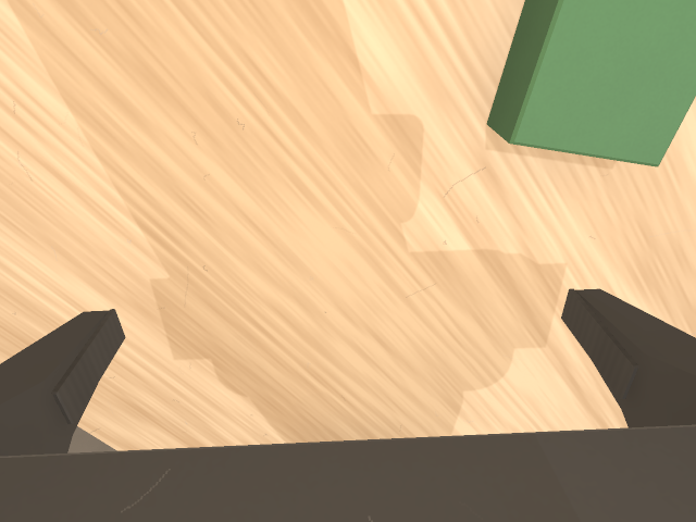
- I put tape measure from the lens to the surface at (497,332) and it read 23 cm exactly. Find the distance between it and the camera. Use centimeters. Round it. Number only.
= 23
